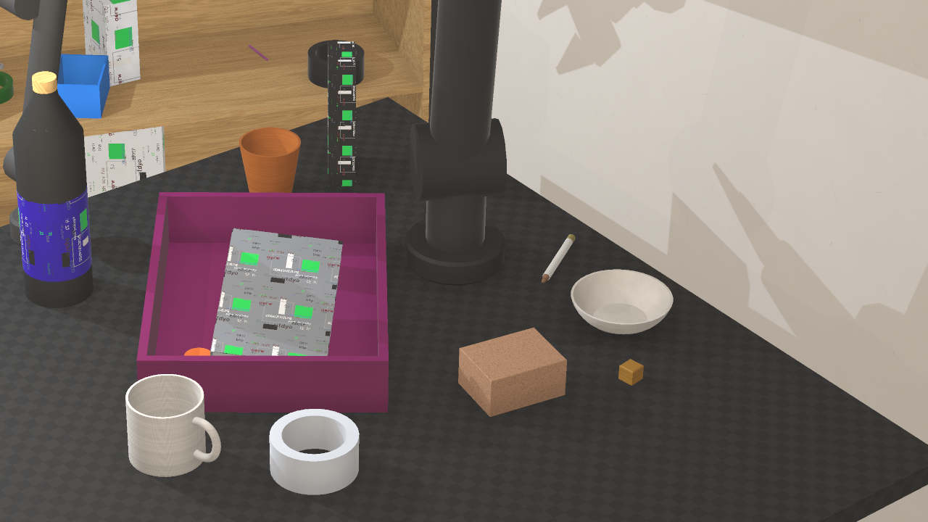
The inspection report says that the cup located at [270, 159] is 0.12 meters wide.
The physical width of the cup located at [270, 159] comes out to 0.12 meters.
